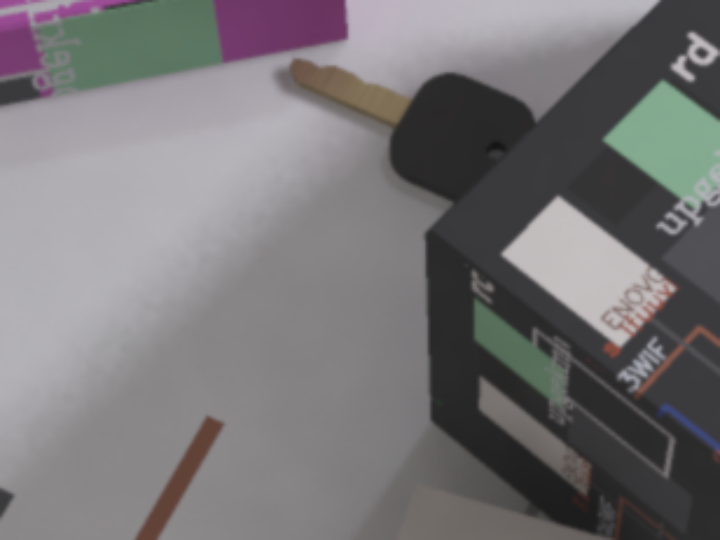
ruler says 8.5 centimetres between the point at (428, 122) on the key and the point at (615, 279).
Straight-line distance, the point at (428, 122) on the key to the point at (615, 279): 8.5 centimetres.
